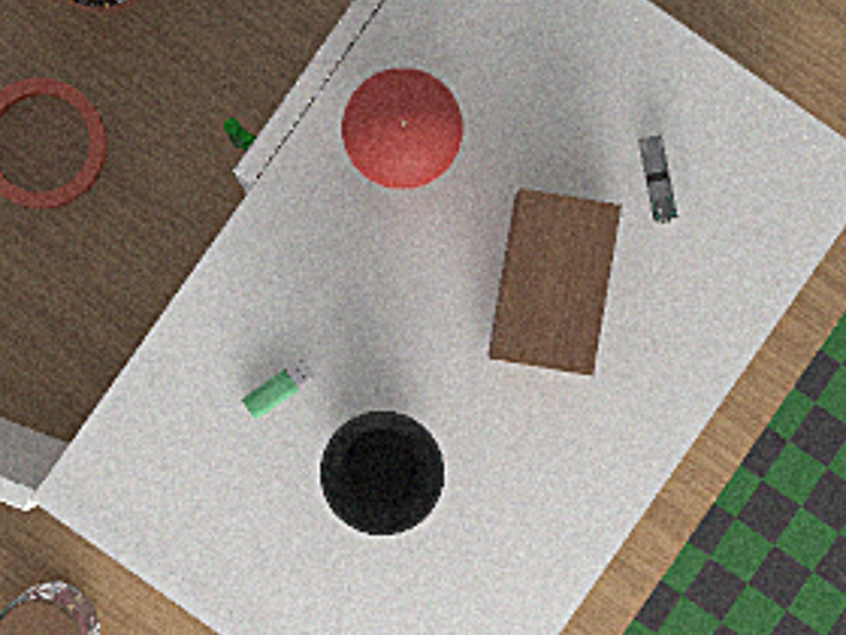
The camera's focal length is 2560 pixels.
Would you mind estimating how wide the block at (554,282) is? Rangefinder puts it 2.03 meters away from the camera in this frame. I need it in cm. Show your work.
Distance from the camera = 203.0 cm (from the question)
Opposite edges: (501, 272), (605, 290)
Span in pixels = sqrt((605 - 501)**2 + (290 - 272)**2) = 106 px
Physical span = distance from the camera * span in pixels / focal length = 203.0 * 106 / 2560 = 8.4 cm
